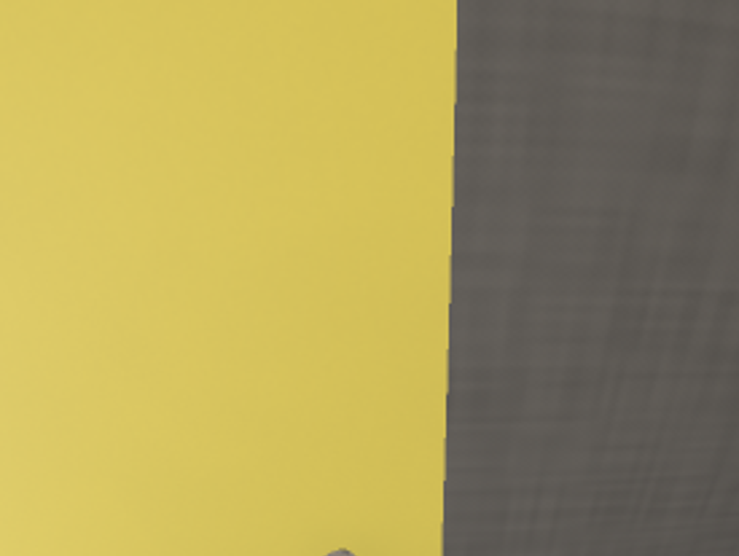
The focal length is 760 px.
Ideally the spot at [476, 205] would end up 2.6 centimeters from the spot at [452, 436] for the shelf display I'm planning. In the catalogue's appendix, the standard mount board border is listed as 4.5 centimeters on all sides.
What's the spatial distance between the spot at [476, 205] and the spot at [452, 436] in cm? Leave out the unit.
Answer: 3.1
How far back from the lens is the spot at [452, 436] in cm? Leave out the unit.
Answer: 9.1
